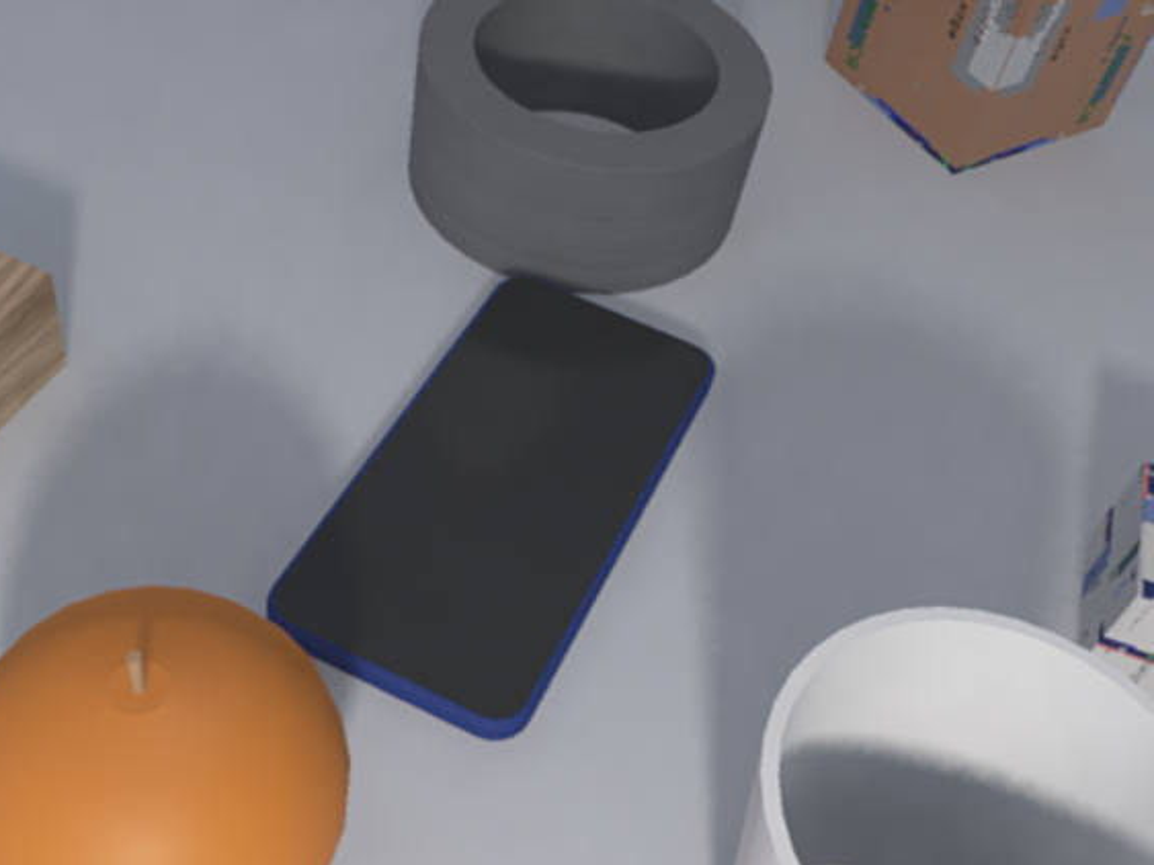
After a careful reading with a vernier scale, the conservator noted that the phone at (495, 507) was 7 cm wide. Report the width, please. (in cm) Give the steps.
Real size ~ 7.0 cm (as stated)
No estimate is needed, so the answer is 7.0 cm.
